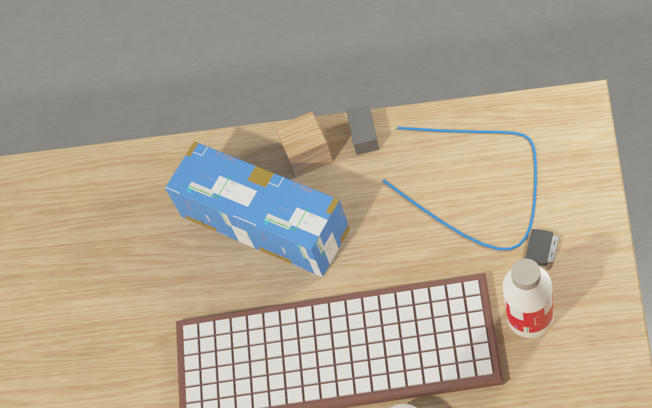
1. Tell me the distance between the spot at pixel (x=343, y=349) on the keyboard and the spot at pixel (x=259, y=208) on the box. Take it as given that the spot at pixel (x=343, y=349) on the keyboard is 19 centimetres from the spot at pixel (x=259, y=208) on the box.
19 centimetres
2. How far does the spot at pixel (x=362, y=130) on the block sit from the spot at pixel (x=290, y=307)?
24 centimetres
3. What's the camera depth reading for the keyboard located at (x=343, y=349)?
155 centimetres
